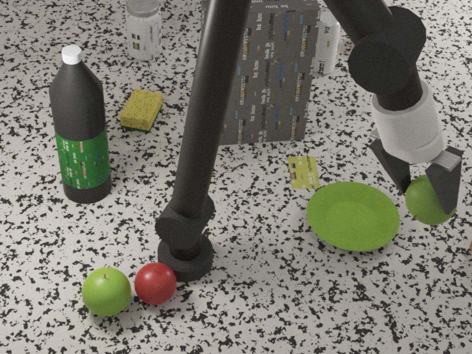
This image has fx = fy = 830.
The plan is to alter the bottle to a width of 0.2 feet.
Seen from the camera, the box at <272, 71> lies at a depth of 5 feet.
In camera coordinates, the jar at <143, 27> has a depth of 5.7 feet.
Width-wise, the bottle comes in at 0.3 feet.
